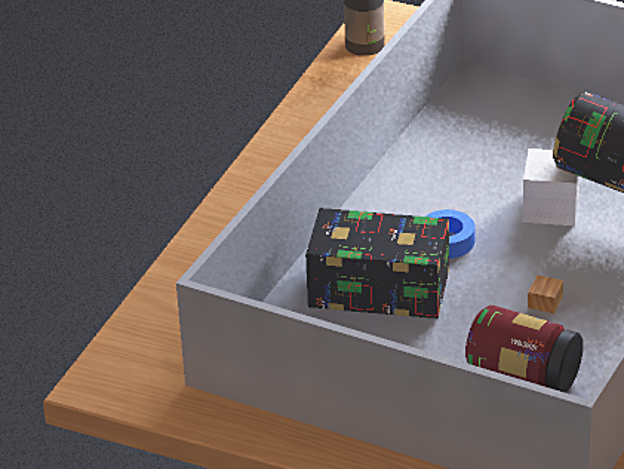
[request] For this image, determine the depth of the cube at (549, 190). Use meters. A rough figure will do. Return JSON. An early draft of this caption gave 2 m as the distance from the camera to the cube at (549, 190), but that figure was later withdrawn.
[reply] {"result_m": 2.5}
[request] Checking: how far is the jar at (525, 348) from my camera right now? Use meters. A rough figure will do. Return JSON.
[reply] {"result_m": 2.3}
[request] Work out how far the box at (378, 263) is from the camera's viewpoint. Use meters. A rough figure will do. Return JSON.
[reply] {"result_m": 2.4}
